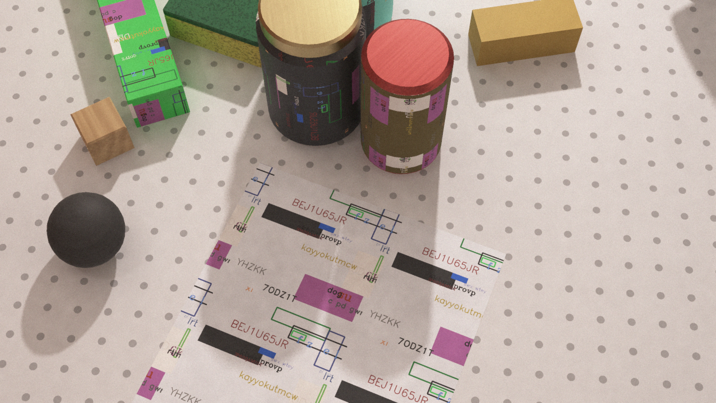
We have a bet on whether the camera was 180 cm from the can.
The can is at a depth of 67 cm.
